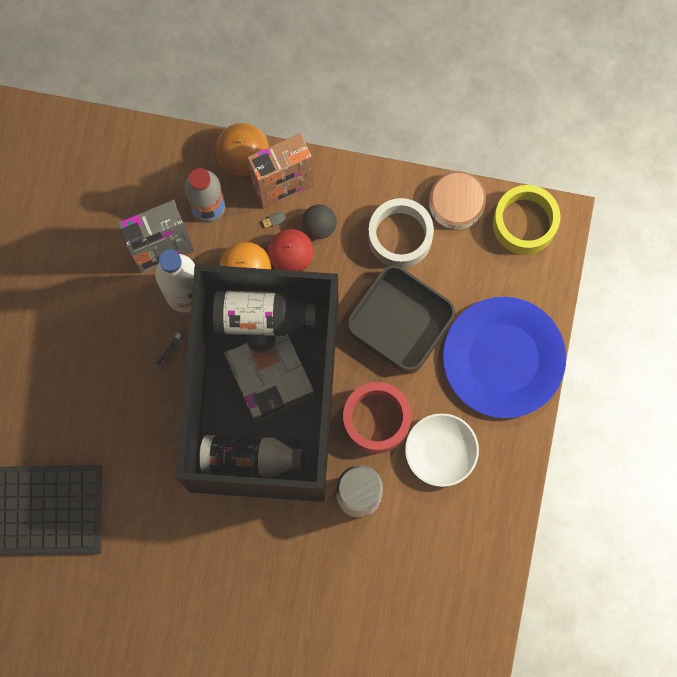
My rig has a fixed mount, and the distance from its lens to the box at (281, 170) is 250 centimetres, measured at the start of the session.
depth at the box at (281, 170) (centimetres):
250
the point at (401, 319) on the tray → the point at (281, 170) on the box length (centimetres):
30
